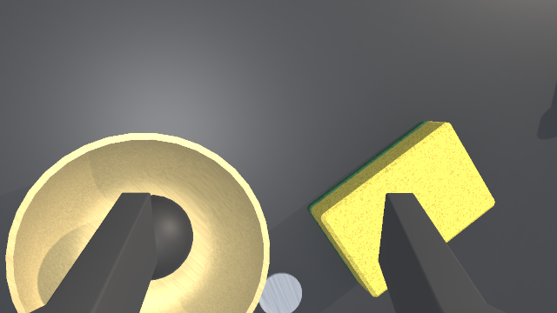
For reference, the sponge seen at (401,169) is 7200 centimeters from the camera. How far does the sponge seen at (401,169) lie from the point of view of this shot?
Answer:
7200 centimeters can't be right. It looks like about 25 centimeters.
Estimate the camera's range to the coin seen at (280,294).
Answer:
27 centimeters
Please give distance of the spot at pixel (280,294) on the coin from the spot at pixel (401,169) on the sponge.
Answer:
10 centimeters
